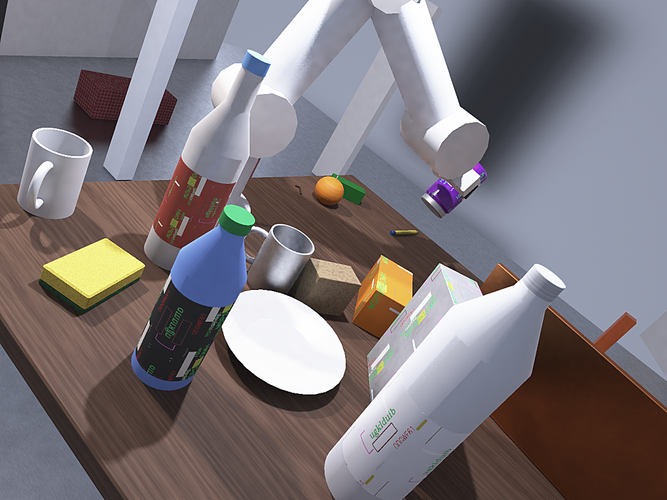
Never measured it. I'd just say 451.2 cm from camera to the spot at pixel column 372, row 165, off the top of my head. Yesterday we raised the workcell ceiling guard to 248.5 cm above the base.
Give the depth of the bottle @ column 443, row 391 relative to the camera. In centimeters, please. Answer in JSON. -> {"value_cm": 41.1}
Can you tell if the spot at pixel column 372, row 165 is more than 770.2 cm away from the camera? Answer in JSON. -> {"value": false}
